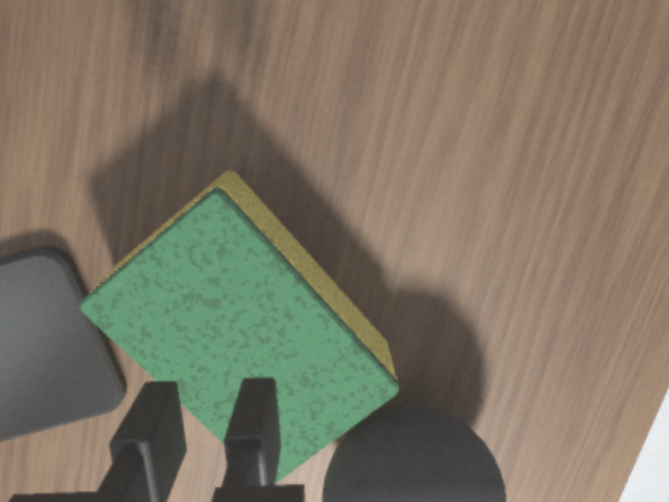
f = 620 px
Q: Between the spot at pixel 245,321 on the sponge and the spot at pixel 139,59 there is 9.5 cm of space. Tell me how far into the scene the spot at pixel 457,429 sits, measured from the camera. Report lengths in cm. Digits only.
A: 21.6
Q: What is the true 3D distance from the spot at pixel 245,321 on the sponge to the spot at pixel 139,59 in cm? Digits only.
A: 9.5
